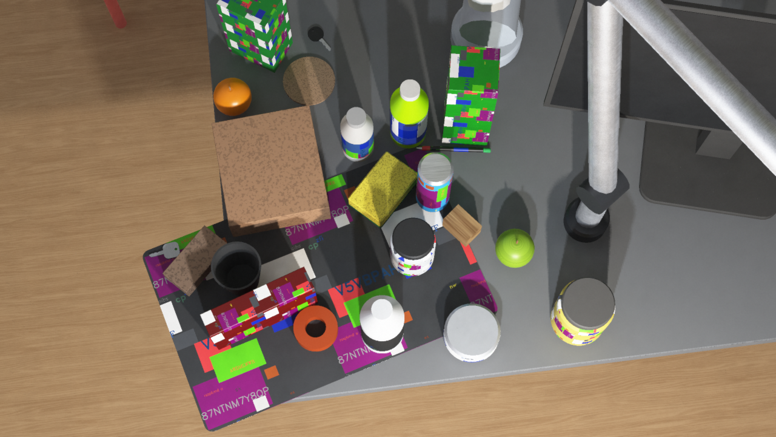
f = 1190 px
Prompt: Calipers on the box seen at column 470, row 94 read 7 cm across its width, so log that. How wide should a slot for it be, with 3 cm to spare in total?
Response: It works out to 10 cm.

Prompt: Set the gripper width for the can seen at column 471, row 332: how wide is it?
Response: 8 cm

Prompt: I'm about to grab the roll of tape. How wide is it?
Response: 6 cm wide.

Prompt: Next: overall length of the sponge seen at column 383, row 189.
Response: It's 10 cm long.

